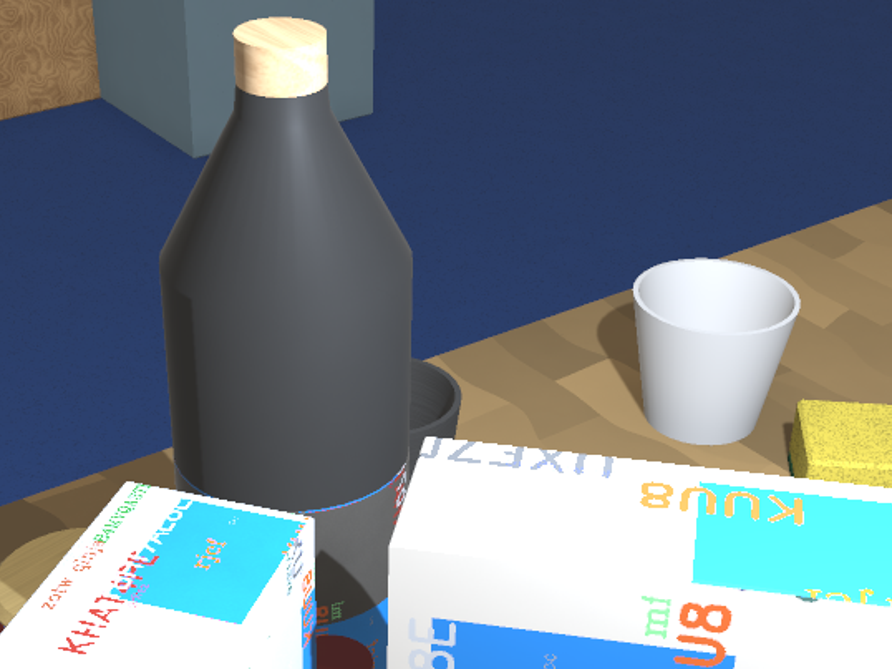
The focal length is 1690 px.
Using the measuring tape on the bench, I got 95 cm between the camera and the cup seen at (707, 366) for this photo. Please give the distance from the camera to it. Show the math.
Distance from the camera = 95.0 cm (your figure)
There's nothing to calculate: the depth is 95.0 cm.
